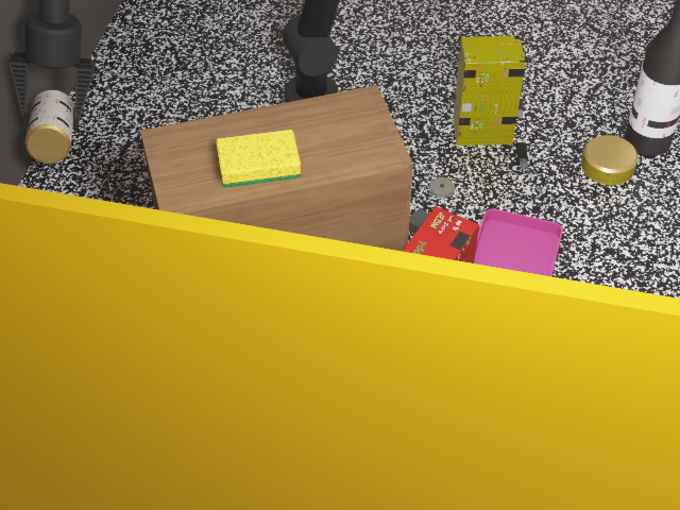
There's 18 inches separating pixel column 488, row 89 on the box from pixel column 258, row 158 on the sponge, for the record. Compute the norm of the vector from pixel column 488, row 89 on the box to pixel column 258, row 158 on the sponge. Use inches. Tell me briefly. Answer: 18 inches, going by the figure you gave.
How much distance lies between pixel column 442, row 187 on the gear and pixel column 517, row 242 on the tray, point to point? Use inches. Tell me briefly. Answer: Straight line: 5.6 inches.
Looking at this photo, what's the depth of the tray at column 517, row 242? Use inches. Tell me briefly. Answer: That's 60.5 inches.
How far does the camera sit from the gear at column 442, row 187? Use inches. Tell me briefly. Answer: 63.3 inches from the camera.
